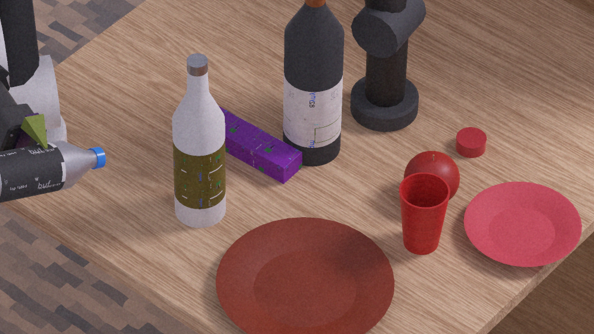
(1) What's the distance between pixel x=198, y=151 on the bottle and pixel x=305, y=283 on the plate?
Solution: About 0.25 m.
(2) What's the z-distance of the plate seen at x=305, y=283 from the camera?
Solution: About 3.52 m.
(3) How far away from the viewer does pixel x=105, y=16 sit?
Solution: About 5.27 m.
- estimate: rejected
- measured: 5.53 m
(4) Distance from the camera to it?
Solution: 5.53 m.
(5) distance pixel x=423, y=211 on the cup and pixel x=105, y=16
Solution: About 2.01 m.
